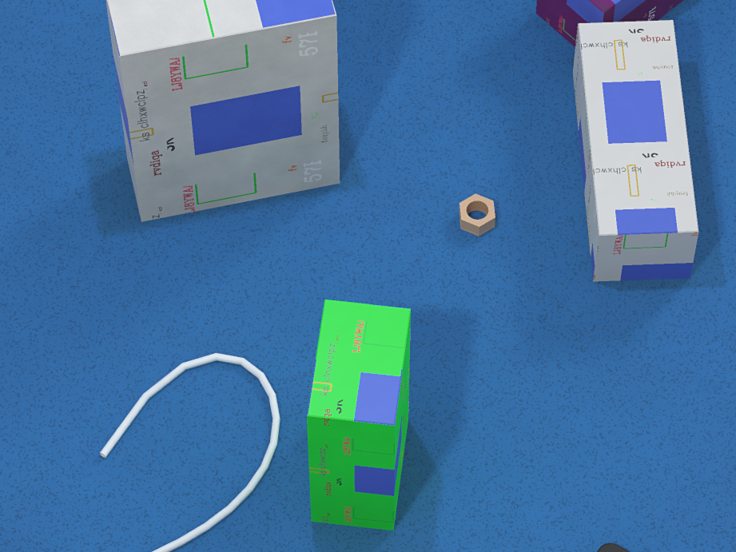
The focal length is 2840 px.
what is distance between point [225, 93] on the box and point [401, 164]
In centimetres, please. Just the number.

20

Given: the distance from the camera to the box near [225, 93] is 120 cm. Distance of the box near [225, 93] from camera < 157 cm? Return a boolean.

True

